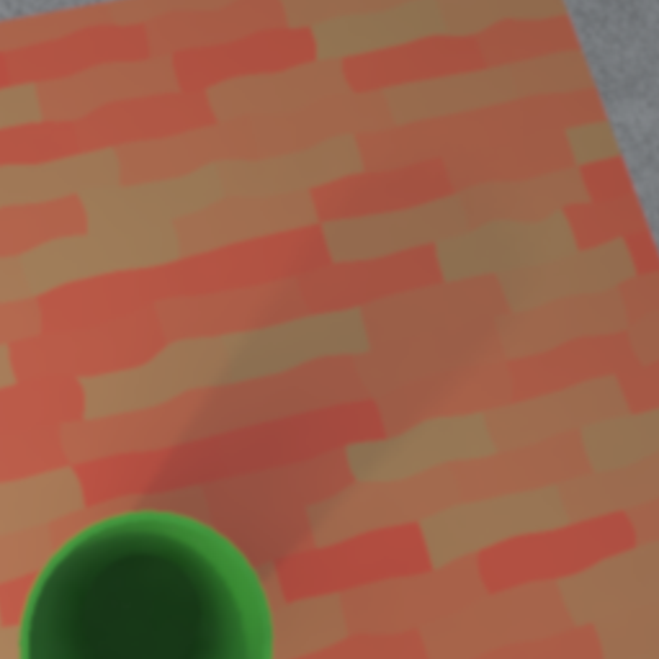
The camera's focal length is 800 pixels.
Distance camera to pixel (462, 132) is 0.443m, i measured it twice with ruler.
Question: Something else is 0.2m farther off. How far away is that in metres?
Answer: 0.643m

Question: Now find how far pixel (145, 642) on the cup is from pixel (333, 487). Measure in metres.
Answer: 0.111m

